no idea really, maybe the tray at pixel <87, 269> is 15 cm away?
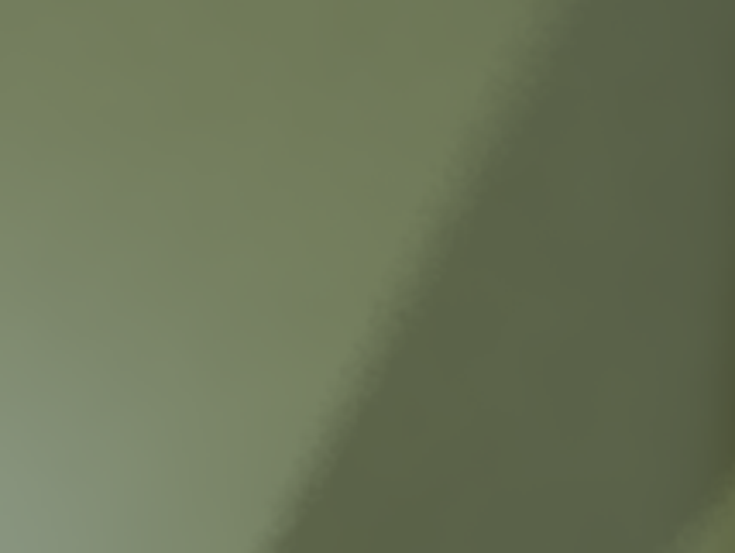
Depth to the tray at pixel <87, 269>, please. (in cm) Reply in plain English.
The camera sees the tray at pixel <87, 269> at a depth of 17 cm.
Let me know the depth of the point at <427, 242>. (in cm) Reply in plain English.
The scene depth at the point at <427, 242> is 18 cm.
